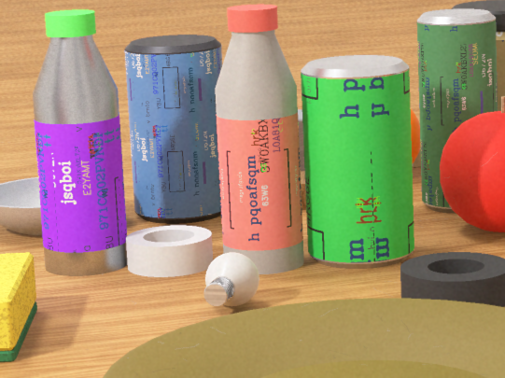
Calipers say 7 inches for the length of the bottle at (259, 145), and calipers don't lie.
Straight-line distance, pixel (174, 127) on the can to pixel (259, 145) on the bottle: 6.4 inches.
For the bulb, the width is 1.3 inches.
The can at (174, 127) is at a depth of 50.3 inches.
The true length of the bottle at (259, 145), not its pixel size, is 7 inches.
